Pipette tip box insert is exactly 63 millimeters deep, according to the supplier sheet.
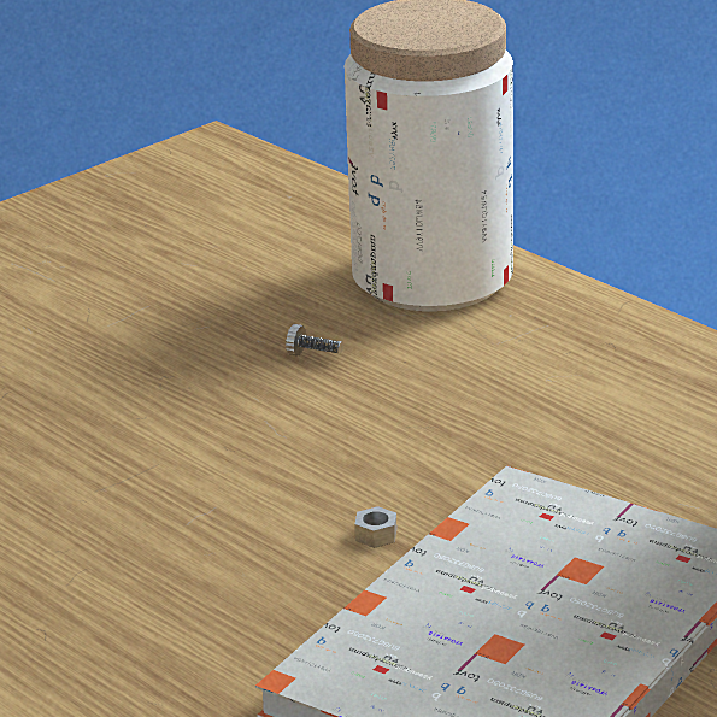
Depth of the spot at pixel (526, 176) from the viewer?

The spot at pixel (526, 176) is at a depth of 3030 millimeters.

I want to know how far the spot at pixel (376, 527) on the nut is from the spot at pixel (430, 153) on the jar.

Measured point to point, the spot at pixel (376, 527) on the nut and the spot at pixel (430, 153) on the jar are 213 millimeters apart.

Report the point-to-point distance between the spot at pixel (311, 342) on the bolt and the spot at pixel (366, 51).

The distance from the spot at pixel (311, 342) on the bolt to the spot at pixel (366, 51) is 135 millimeters.

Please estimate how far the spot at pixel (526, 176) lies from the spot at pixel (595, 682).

From the spot at pixel (526, 176) to the spot at pixel (595, 682) it is 2153 millimeters.

